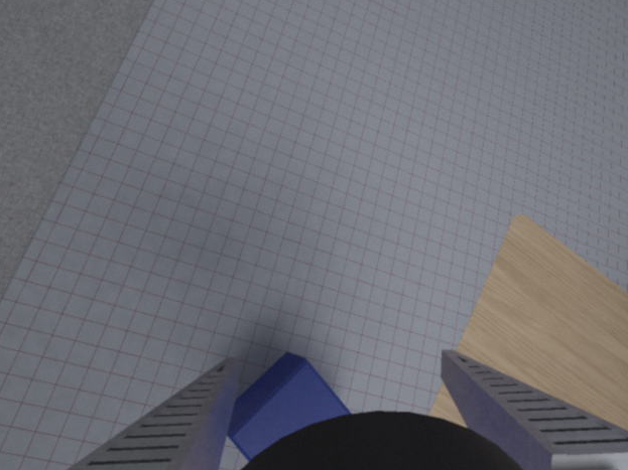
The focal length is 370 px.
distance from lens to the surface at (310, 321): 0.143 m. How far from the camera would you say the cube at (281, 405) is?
0.106 m.
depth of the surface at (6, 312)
0.117 m.
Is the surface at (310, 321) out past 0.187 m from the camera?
No.
